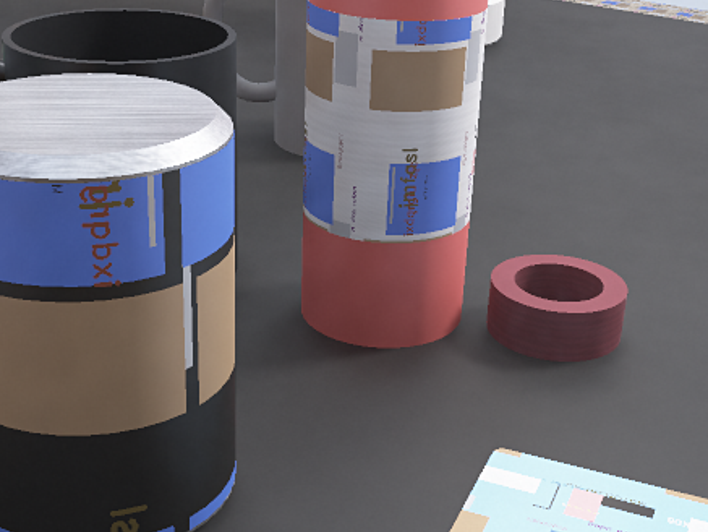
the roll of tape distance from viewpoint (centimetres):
39.8
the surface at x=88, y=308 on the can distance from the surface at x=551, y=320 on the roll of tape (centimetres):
18.6
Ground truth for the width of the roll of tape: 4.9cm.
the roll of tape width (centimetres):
4.9
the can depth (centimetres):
27.8
